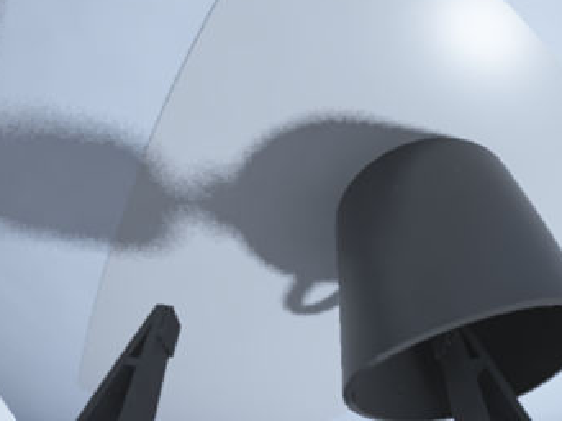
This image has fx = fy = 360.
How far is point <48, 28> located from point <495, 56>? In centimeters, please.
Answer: 17.7 cm
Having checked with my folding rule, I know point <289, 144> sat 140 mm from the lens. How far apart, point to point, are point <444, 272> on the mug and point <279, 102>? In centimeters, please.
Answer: 8.3 cm
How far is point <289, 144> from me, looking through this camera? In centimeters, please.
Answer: 14 cm
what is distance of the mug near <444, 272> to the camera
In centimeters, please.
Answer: 8.5 cm
